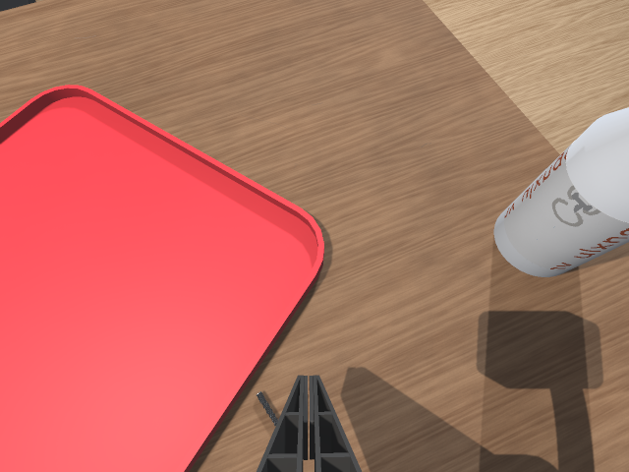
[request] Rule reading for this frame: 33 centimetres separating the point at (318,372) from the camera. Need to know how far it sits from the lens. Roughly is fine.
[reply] That's 33 centimetres.
